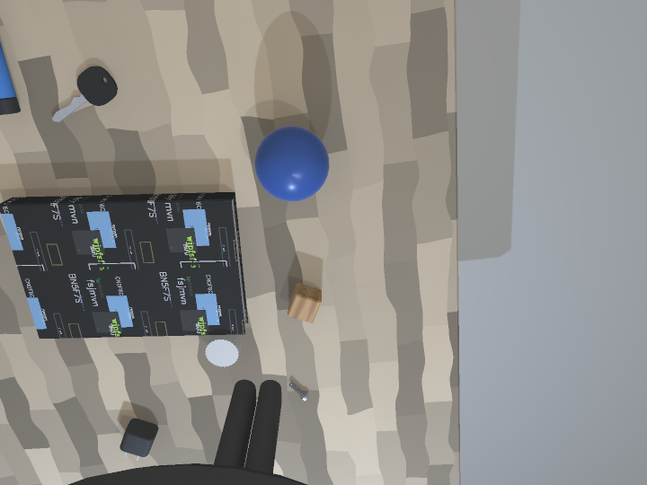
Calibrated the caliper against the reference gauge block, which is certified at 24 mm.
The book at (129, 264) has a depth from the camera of 407 mm.
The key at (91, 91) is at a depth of 367 mm.
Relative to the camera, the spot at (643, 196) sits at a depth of 1053 mm.
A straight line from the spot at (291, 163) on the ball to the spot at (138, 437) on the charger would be 333 mm long.
